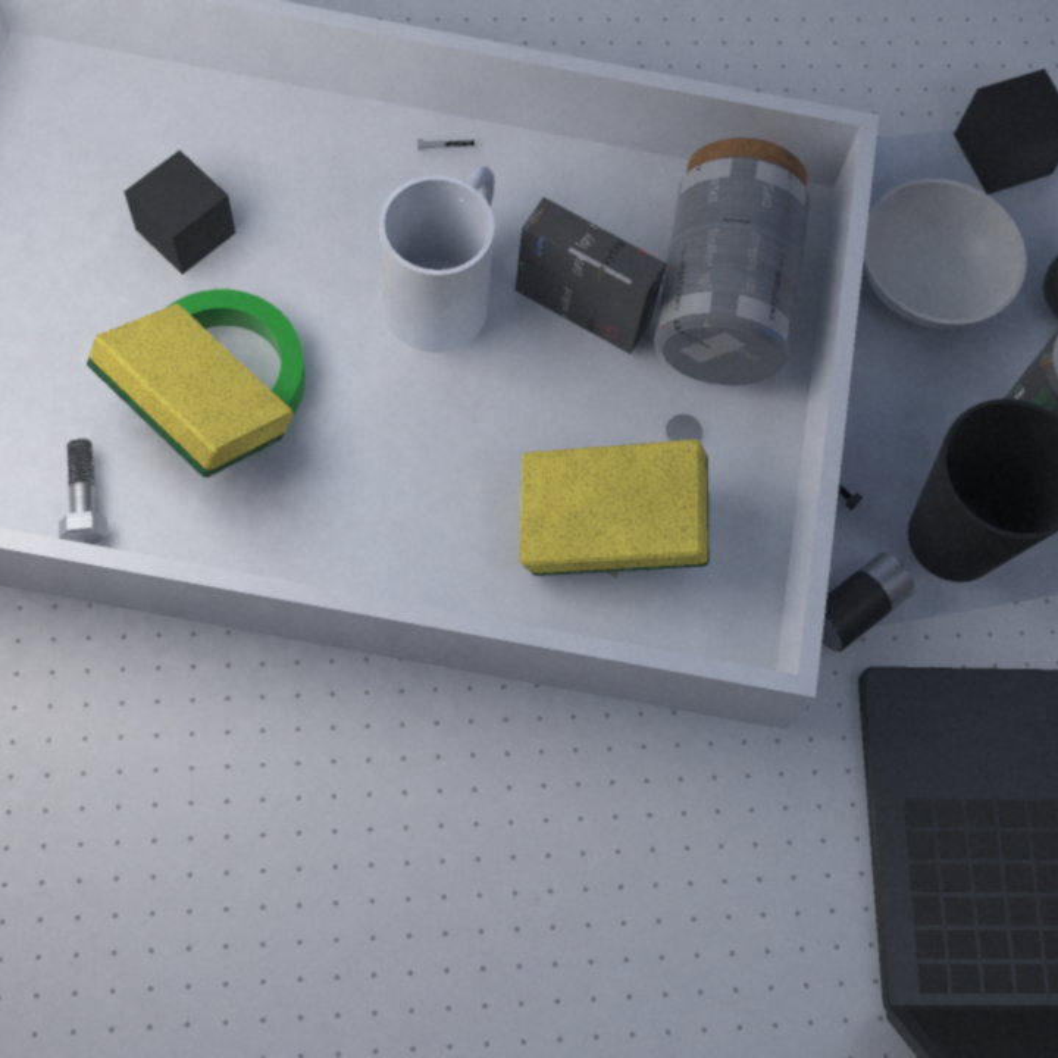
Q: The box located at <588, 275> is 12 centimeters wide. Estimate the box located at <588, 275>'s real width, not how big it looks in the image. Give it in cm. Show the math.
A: Actual size = 12.0 cm (from the question)
There's nothing to calculate: the width is 12.0 cm.
